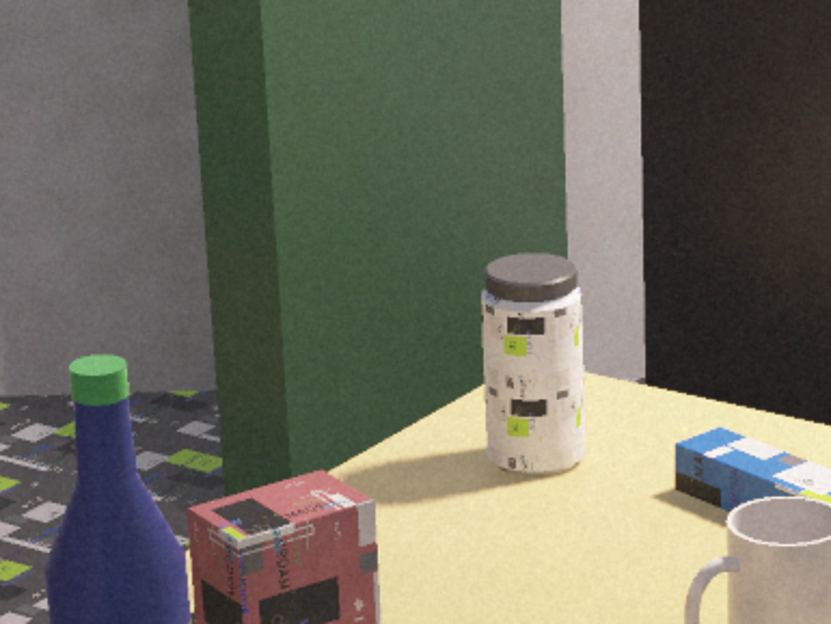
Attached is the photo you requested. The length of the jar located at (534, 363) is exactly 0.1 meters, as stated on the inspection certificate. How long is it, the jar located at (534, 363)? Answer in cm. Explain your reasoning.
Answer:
Actual size = 10.0 cm, as given
Answer: 10.0 cm
